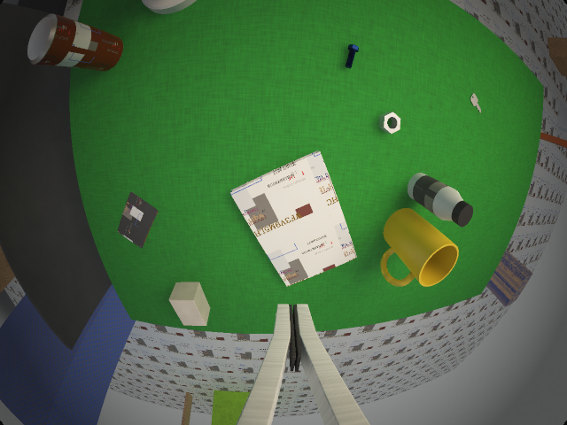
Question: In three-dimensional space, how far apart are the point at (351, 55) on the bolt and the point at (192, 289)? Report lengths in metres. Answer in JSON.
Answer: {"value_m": 0.411}

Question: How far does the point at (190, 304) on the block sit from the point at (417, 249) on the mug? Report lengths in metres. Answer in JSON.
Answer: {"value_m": 0.343}

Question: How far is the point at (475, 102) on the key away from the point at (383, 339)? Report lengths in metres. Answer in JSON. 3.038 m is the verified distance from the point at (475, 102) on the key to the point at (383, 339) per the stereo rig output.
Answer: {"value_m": 3.038}

